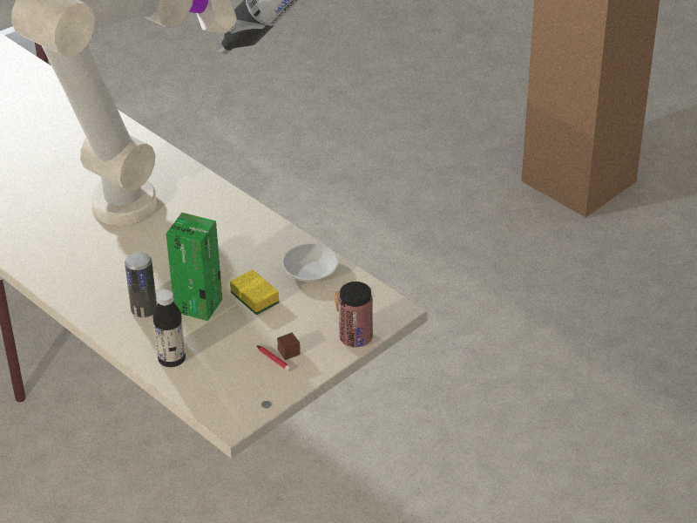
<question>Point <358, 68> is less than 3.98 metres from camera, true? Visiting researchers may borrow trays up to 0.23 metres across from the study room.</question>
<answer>no</answer>
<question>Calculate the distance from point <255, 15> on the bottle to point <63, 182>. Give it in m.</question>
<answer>0.56 metres</answer>
